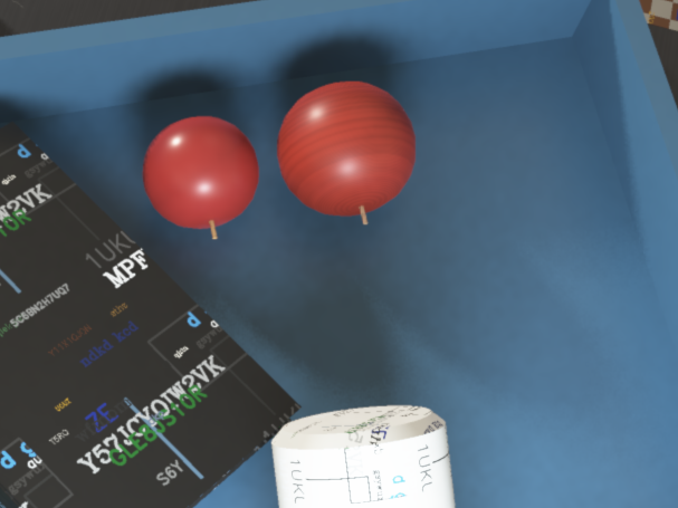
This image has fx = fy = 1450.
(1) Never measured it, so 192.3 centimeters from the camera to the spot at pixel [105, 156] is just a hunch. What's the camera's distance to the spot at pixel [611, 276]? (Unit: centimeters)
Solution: 84.4 centimeters
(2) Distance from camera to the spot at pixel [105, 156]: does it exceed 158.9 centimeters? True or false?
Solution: False
